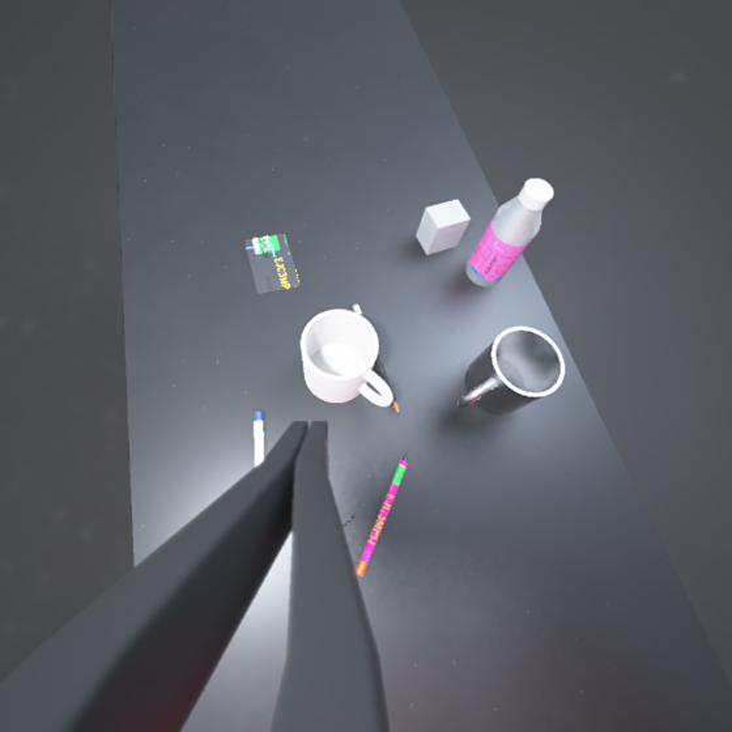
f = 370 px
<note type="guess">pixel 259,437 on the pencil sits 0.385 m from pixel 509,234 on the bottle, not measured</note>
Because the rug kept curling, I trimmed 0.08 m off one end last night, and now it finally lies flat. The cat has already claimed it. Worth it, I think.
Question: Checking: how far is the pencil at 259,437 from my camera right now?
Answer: about 0.389 m

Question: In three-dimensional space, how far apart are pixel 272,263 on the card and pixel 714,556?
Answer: about 1.774 m

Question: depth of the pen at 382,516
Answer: about 0.374 m

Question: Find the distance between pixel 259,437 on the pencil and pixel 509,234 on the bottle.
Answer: about 0.355 m

